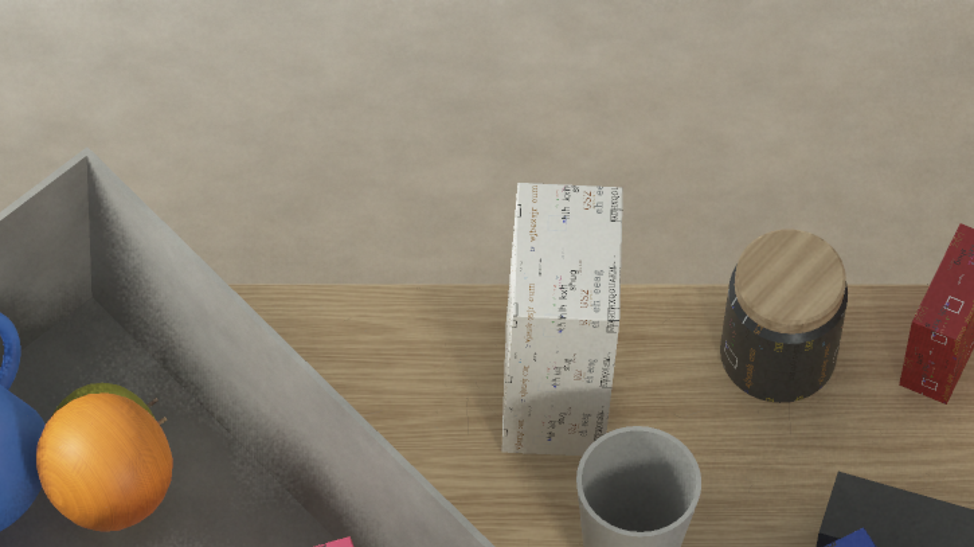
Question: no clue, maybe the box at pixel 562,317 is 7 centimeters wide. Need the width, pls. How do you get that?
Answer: Distance ~ 357.3 cm
Endpoints: (506, 317), (619, 322)
Size in the image = sqrt((619 - 506)**2 + (322 - 317)**2) = 113 px
Focal length ~ 6180 px
Physical size = distance * size in the image / focal length = 357.3 * 113 / 6180 = 6.5 cm
